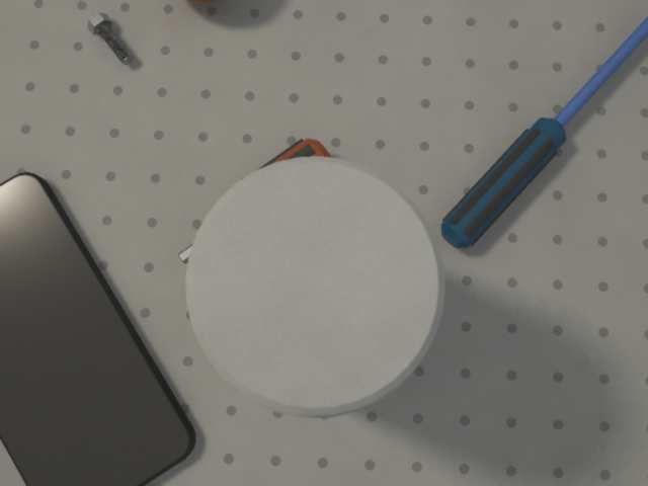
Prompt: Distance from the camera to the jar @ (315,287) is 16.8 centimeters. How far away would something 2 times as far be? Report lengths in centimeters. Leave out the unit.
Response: 33.6

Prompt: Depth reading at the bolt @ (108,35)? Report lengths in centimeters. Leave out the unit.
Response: 31.3

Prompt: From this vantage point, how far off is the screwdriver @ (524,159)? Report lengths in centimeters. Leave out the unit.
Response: 29.7

